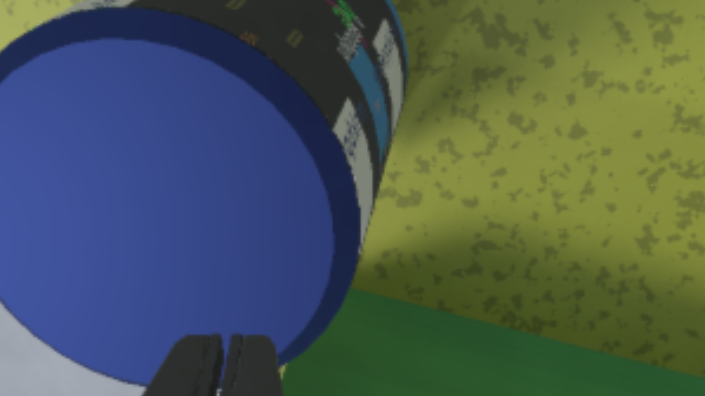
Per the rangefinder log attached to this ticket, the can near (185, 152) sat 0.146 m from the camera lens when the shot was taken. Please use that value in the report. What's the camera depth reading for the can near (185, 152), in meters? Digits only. 0.146
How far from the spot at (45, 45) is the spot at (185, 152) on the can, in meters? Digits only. 0.025
